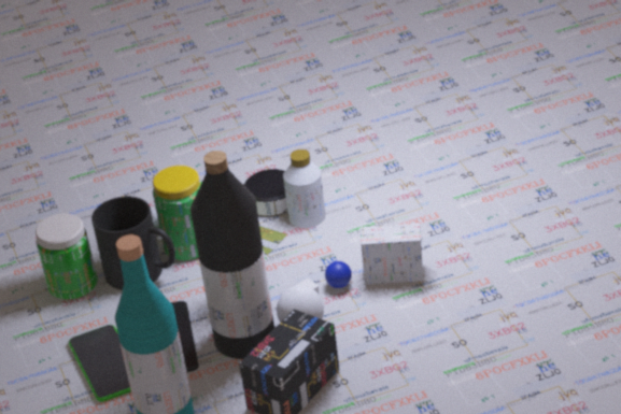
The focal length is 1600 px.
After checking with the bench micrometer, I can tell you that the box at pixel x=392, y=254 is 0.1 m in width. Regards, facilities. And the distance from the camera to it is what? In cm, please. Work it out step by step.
Actual size = 10.0 cm (as stated)
Edges: (362, 256), (421, 252)
Size in the image = √((421 − 362)² + (256 − 252)²) = 59 px
Depth = focal length × actual size / size in the image = 1600 × 10.0 / 59 = 271.2 cm
